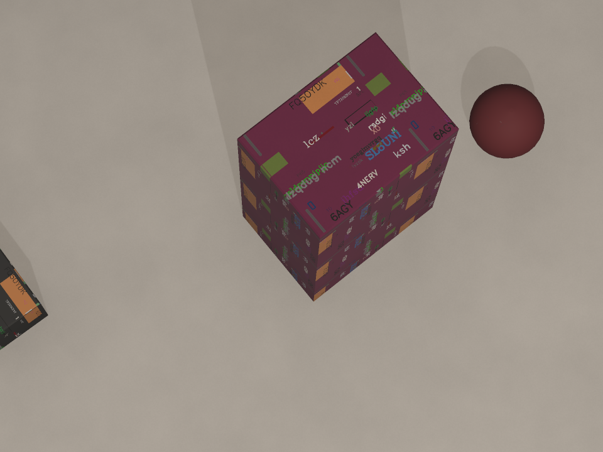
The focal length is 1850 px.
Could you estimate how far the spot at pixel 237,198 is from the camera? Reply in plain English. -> The camera depth at the spot at pixel 237,198 is 107.1 centimetres.
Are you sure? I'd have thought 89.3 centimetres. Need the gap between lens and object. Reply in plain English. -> In camera coordinates, the spot at pixel 237,198 has a depth of 107.1 centimetres.
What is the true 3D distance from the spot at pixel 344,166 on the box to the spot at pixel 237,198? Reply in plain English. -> The 3D distance between the spot at pixel 344,166 on the box and the spot at pixel 237,198 comes to 17.3 centimetres.
